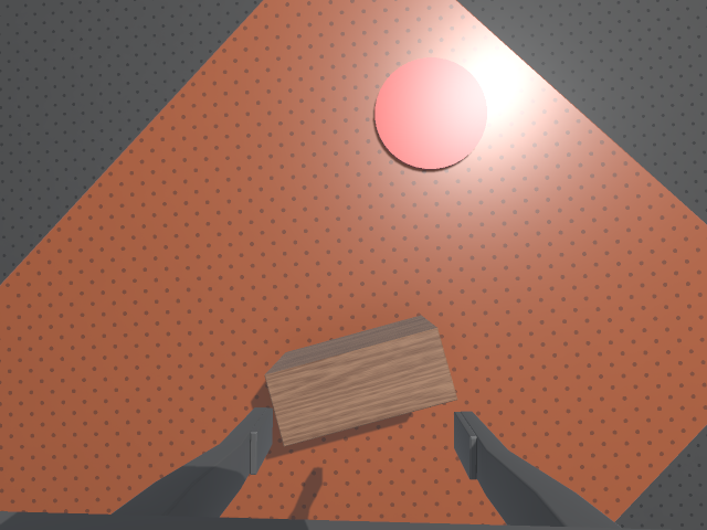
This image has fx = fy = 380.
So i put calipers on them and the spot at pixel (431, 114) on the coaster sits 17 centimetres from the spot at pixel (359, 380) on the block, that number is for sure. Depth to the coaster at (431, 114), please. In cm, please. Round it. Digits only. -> 25
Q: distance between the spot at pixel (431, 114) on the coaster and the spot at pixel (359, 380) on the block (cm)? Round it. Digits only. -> 17
